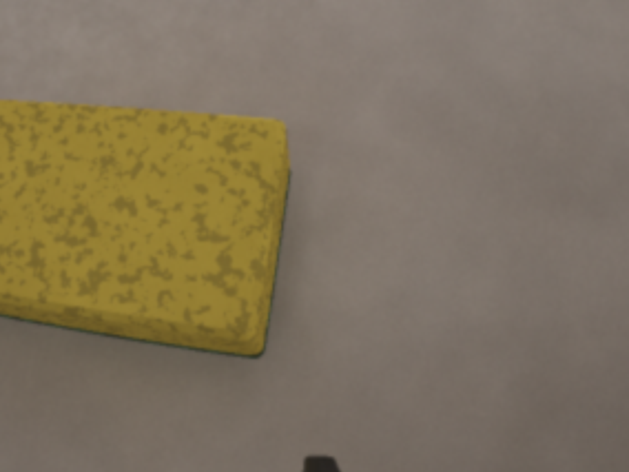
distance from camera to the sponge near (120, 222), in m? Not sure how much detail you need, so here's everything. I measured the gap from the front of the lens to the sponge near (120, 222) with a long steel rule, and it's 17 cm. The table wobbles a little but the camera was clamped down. 0.17
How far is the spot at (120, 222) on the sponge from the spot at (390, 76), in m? 0.103
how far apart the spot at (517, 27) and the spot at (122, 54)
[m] 0.14
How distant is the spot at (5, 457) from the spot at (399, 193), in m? 0.143
